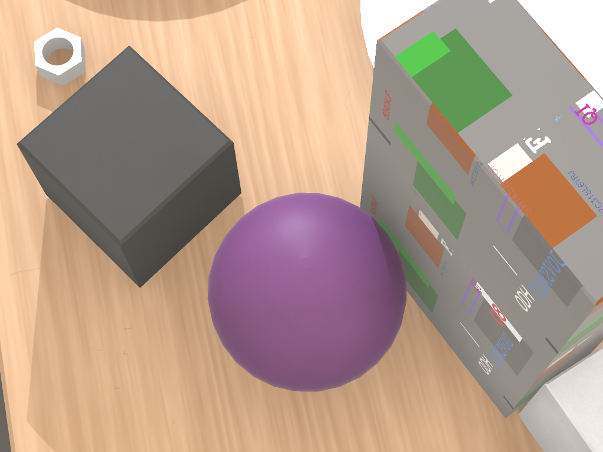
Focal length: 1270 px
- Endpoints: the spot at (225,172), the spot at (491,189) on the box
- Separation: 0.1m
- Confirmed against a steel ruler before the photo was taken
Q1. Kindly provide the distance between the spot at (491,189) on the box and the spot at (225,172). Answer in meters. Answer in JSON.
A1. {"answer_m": 0.1}

